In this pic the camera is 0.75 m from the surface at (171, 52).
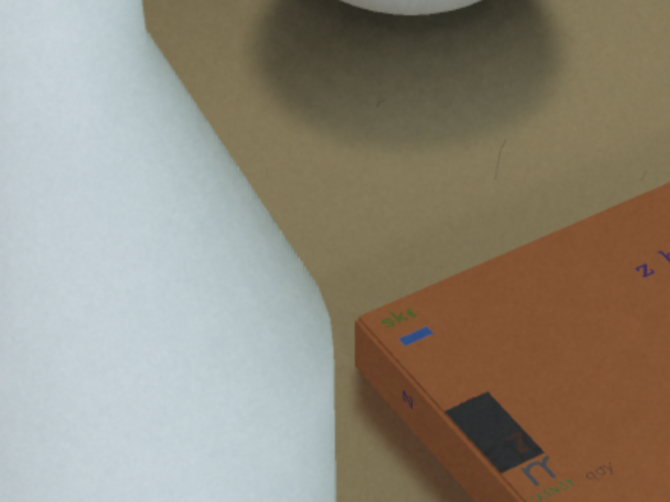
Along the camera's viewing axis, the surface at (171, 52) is 0.75 m out.
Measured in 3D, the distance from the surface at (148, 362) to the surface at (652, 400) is 0.302 m.
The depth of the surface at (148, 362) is 0.333 m.
